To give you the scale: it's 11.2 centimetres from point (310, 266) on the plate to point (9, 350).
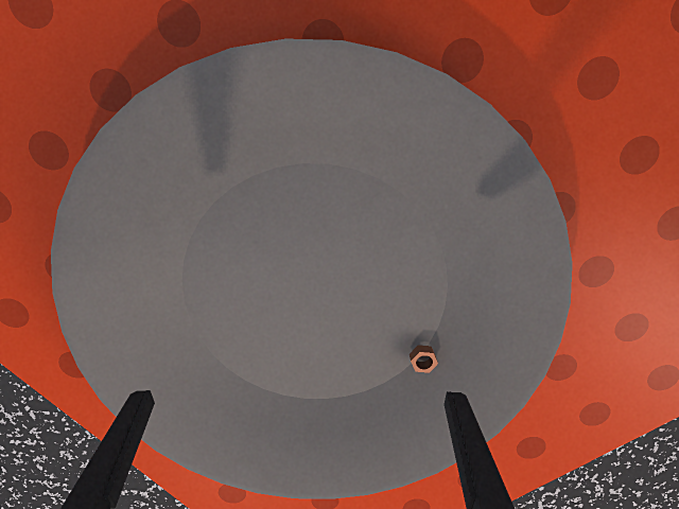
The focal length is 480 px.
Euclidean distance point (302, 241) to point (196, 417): 7.3 centimetres
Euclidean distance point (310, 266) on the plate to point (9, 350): 11.2 centimetres
